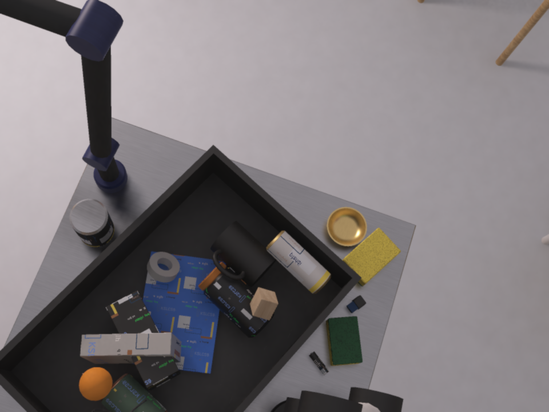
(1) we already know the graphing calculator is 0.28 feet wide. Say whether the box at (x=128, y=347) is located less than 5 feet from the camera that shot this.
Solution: Yes.
